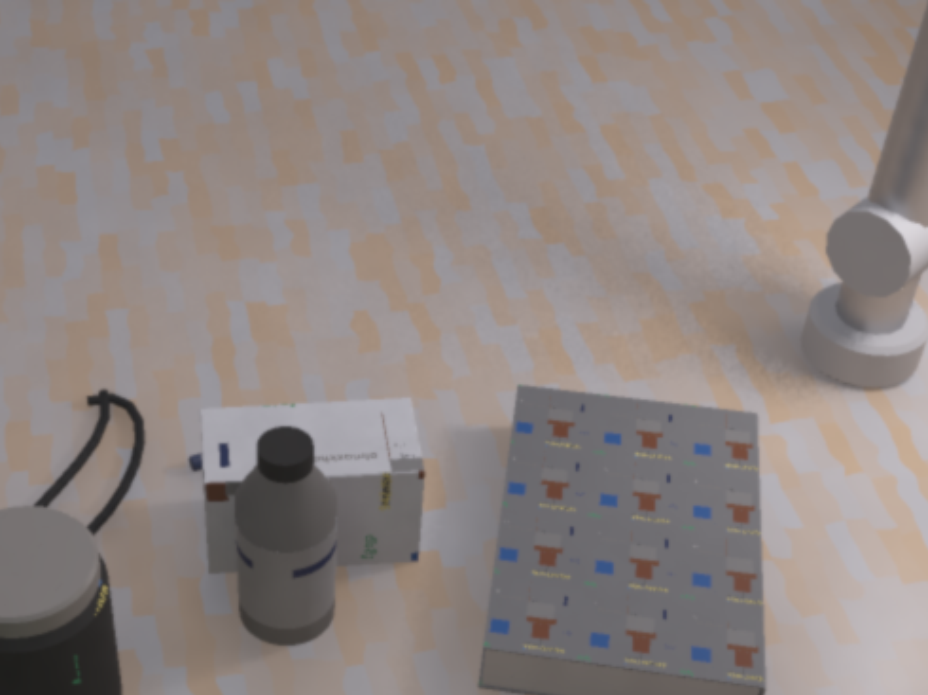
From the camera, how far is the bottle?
approximately 85.3 centimeters
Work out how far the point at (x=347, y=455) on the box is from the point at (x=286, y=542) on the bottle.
approximately 8.4 centimeters
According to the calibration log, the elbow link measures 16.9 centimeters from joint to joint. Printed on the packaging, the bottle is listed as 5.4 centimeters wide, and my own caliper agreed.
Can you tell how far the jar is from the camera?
approximately 78.3 centimeters
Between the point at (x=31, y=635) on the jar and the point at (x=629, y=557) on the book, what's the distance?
approximately 34.6 centimeters
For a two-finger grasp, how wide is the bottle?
5.4 centimeters
